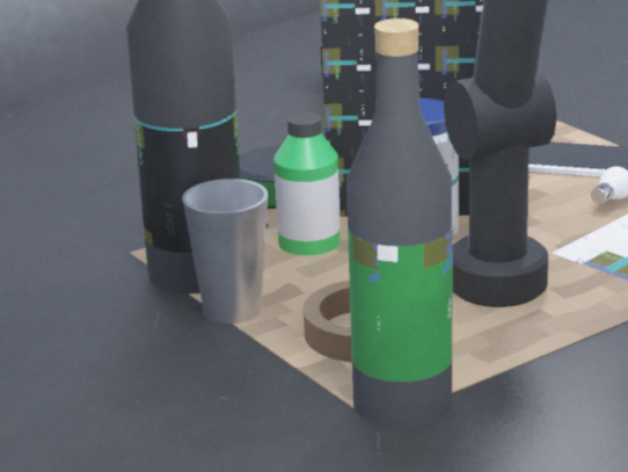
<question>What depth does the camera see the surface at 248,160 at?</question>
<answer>1.64 m</answer>
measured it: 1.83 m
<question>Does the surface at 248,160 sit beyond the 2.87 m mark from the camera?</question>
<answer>no</answer>
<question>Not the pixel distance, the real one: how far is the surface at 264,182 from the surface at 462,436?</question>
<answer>0.5 m</answer>
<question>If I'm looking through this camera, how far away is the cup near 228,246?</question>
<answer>1.53 m</answer>
